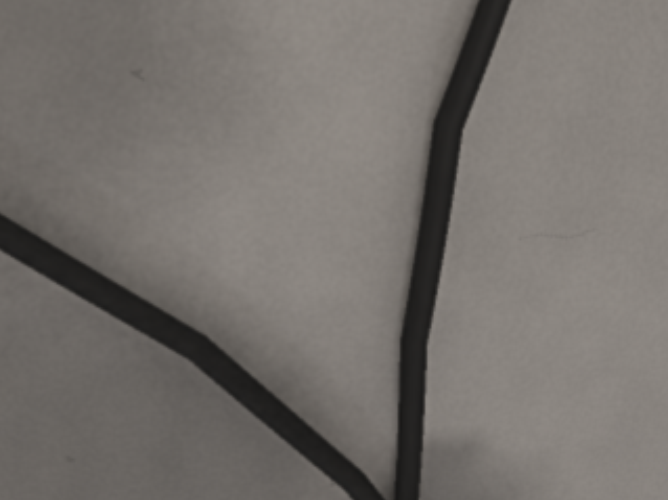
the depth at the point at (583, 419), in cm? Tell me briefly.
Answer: The distance between the lens and the point at (583, 419) is 13.7 centimetres.
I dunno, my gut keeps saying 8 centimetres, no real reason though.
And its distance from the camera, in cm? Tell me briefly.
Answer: The depth of the point at (583, 419) is 13.7 centimetres.
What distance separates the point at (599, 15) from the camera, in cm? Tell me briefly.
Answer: In camera coordinates, the point at (599, 15) has a depth of 11 centimetres.
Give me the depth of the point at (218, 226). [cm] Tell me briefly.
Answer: The distance from the camera to the point at (218, 226) is 10.8 centimetres.
